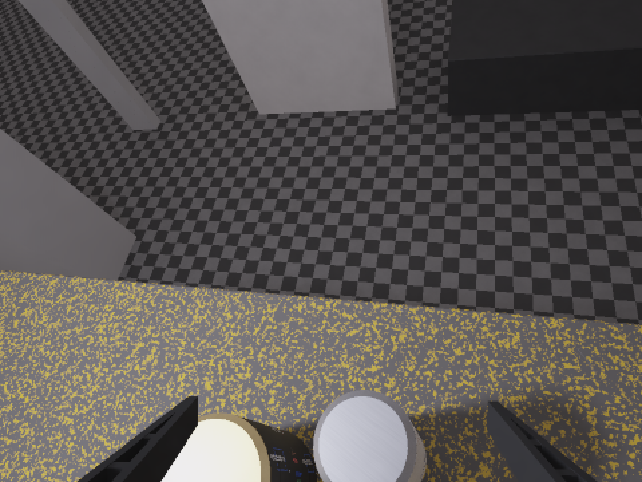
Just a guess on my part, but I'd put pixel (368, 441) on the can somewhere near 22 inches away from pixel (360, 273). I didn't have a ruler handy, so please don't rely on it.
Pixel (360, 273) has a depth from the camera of 56.4 inches.
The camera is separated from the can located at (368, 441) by 8.3 inches.
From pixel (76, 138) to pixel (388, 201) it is 66.1 inches.
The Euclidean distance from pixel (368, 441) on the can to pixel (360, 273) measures 48.4 inches.
